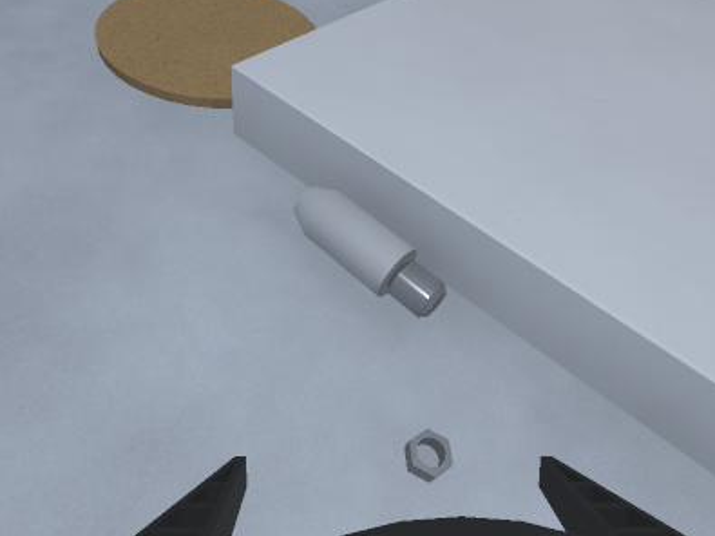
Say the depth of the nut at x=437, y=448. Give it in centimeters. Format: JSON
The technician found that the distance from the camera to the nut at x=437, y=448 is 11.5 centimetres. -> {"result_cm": 11.5}
